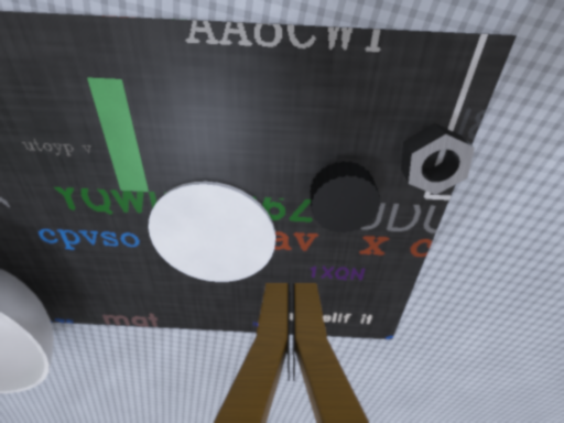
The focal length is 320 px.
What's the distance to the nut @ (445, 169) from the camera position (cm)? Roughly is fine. 19 centimetres
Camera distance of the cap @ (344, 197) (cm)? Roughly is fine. 19 centimetres
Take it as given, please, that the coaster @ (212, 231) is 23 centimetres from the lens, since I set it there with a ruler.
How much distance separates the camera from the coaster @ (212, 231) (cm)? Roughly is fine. 23 centimetres
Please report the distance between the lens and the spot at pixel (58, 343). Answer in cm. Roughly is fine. 33 centimetres
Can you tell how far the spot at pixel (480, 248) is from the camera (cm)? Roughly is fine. 24 centimetres
